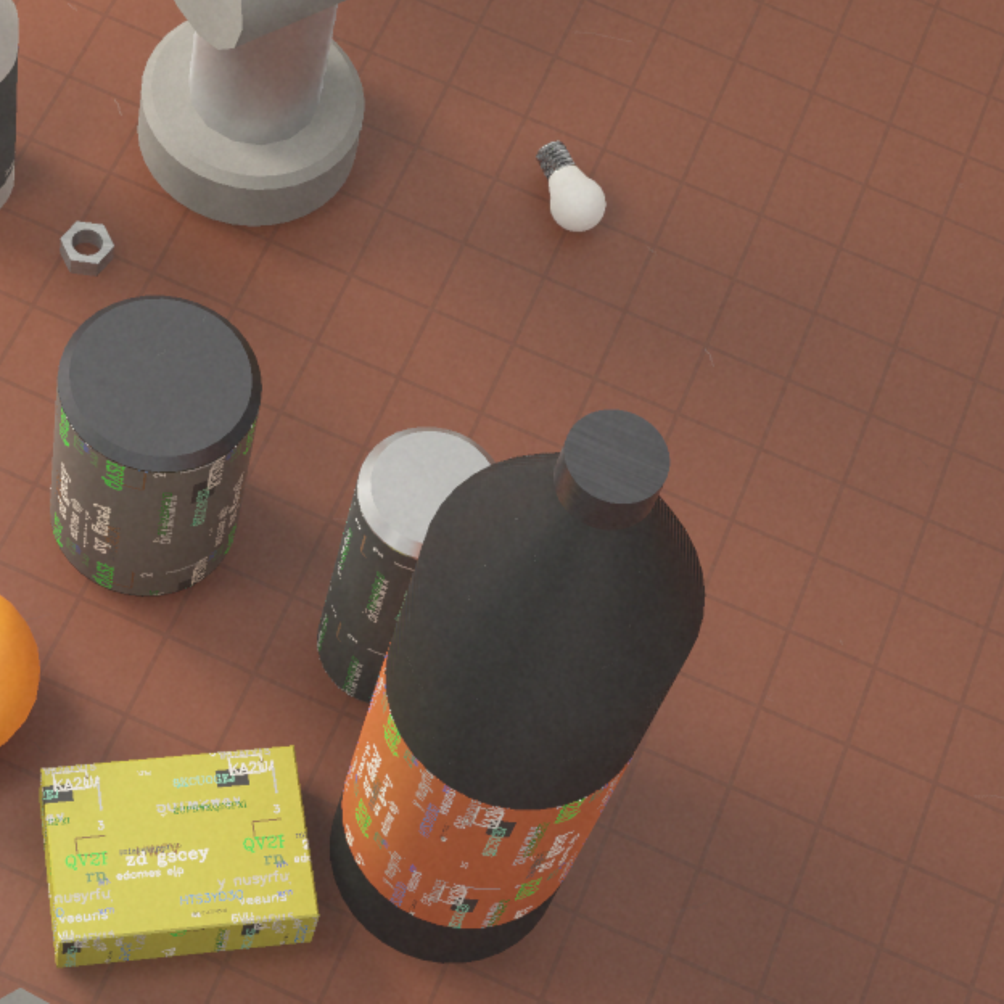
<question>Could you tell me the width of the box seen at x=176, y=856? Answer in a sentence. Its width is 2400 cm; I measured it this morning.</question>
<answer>Roughly 9.4 cm. The 2400 cm figure must have the wrong number or unit.</answer>
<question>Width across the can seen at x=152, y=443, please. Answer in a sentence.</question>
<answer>It measures about 7.2 cm.</answer>
